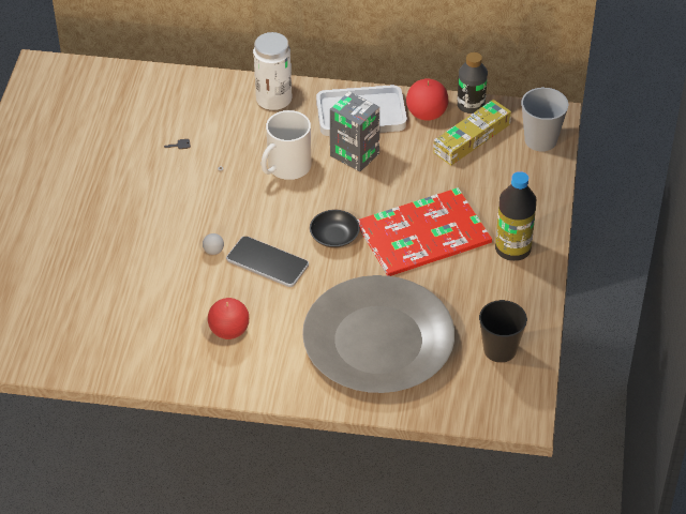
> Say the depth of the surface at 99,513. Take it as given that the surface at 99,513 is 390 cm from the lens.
390 cm.
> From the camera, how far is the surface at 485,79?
About 342 cm.
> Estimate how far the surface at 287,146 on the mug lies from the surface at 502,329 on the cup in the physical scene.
About 55 cm.
